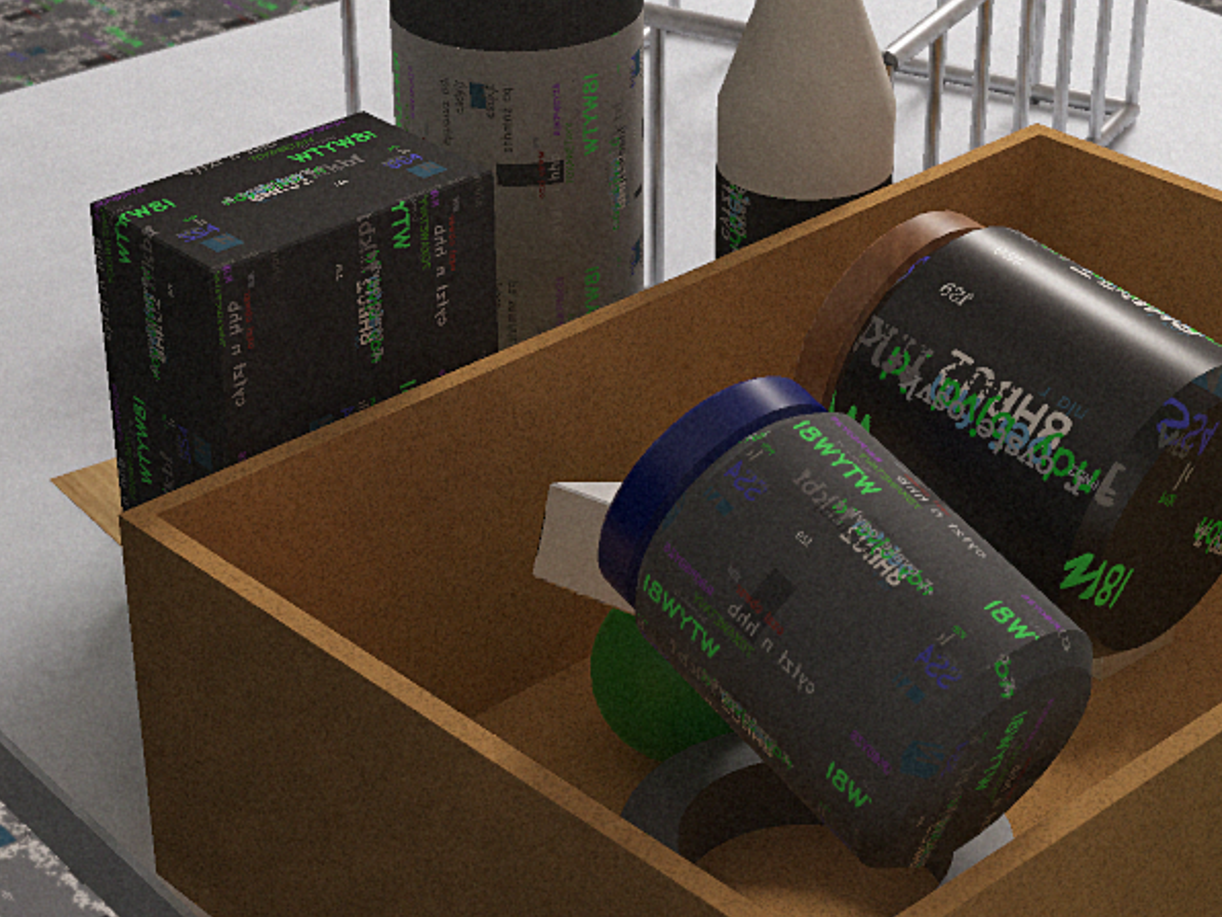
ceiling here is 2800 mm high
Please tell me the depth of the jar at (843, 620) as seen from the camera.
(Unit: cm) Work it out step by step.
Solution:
Real size ≈ 12.2 cm
Edges: (661, 435), (1020, 795)
Size in pixels = √((1020 - 661)² + (795 - 435)²) = 508 px
Focal length ≈ 2810 px
Distance from the camera = focal length × real size / size in pixels = 2810 × 12.2 / 508 = 67.5 cm
